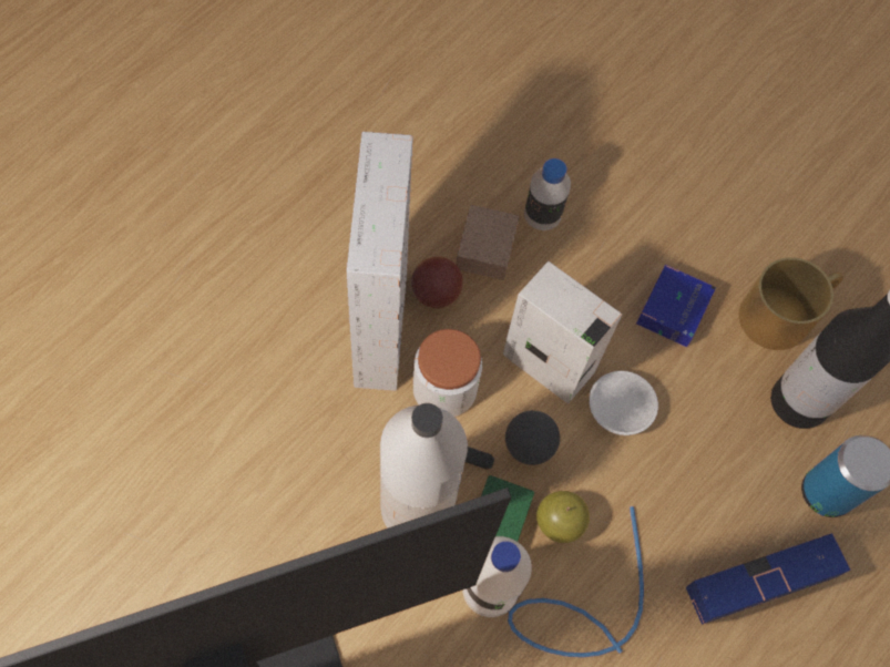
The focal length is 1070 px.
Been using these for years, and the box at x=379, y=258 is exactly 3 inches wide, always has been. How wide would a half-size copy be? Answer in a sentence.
It works out to 1.5 inches.
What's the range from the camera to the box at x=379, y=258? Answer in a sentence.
The depth of the box at x=379, y=258 is 55.5 inches.
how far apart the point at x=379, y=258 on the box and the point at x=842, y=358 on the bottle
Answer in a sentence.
From the point at x=379, y=258 on the box to the point at x=842, y=358 on the bottle it is 27.1 inches.
